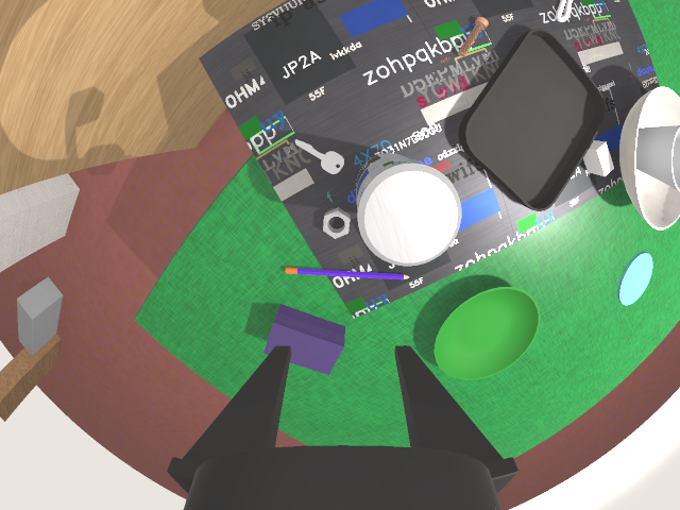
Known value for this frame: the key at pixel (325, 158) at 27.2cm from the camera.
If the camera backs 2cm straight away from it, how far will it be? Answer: 29.2cm
